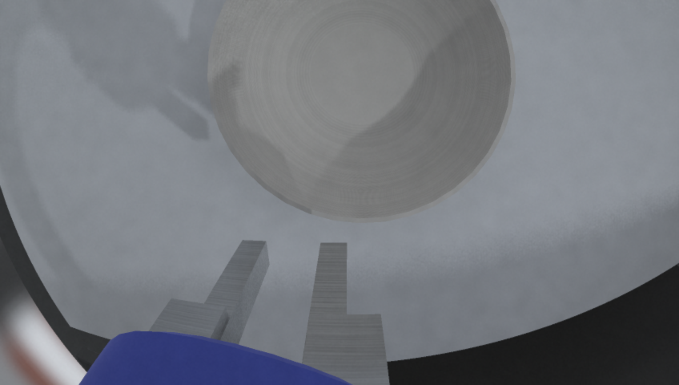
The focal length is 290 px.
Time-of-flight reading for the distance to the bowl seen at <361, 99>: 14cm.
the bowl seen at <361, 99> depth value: 14cm
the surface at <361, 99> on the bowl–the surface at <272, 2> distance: 6.6cm
